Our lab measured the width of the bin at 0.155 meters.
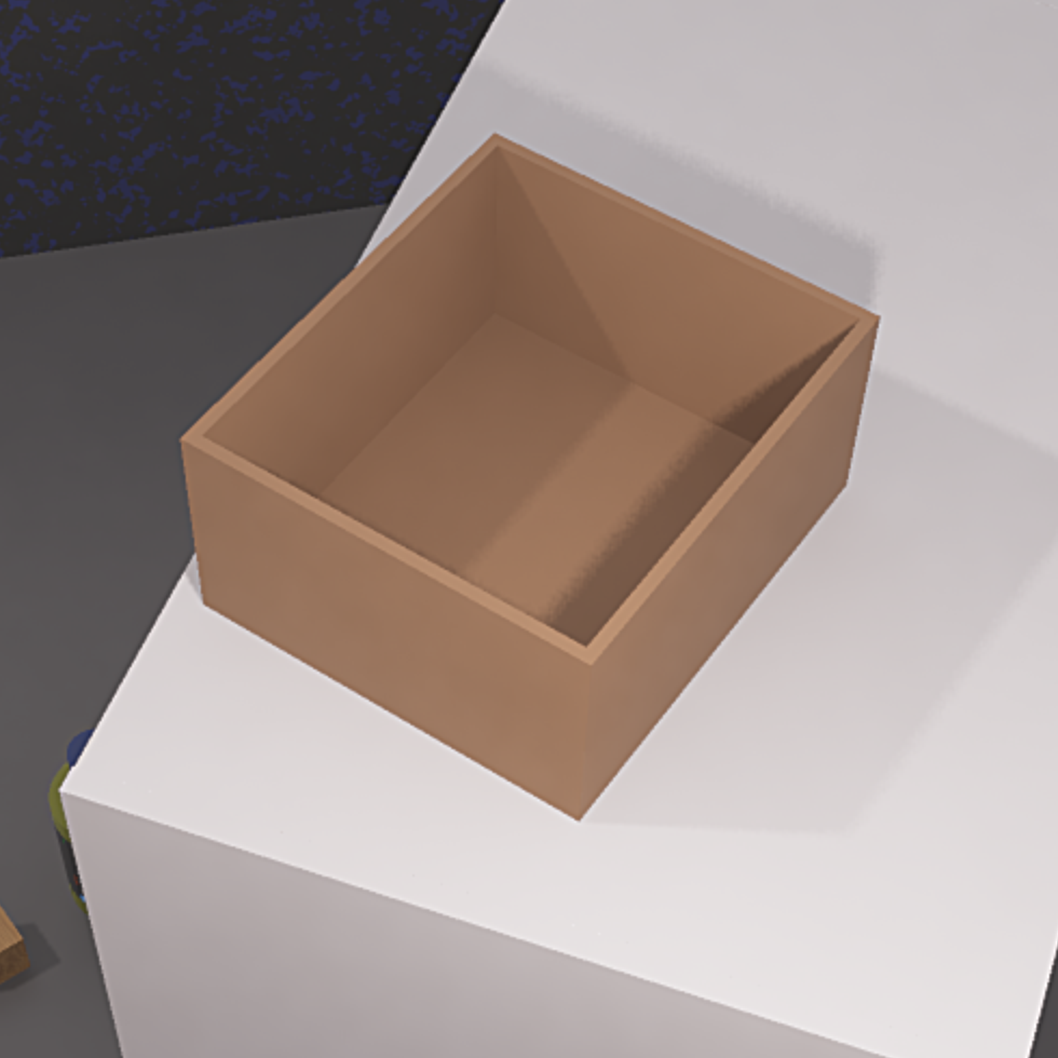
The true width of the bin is 0.155 meters.
